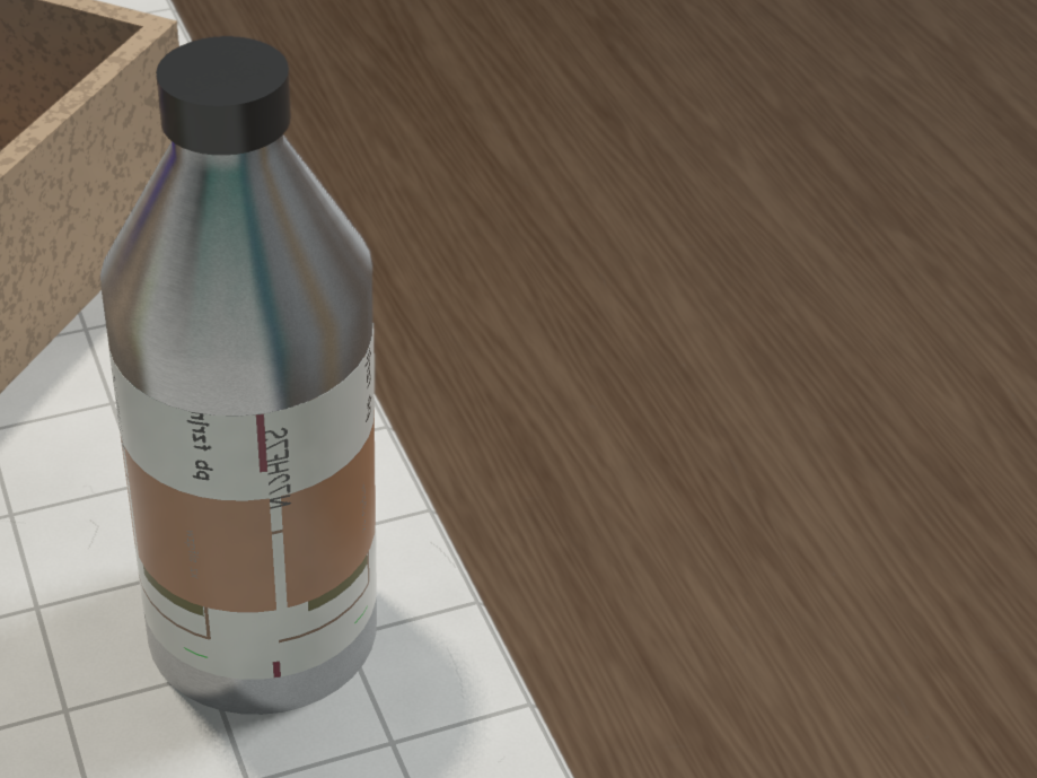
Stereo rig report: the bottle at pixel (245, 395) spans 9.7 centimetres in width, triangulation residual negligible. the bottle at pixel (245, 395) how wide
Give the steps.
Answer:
True span = 9.7 cm (from the question)
So the width is 9.7 cm.
